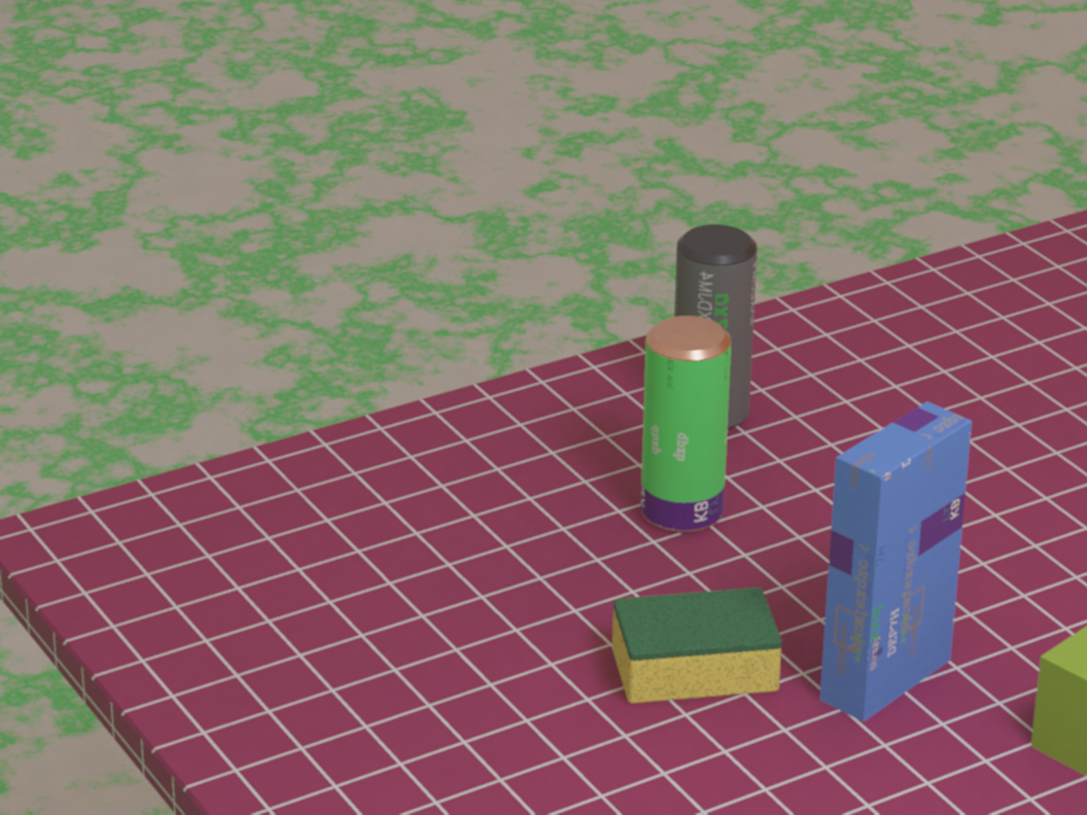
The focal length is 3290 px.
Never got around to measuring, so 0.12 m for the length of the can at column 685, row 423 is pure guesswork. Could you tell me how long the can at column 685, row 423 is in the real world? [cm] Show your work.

Depth ≈ 207.8 cm
Endpoints: (682, 532), (689, 316)
Size in the image = sqrt((689 - 682)^2 + (532 - 316)^2) = 216 px
Real size = depth * size in the image / focal length = 207.8 * 216 / 3290 = 13.6 cm
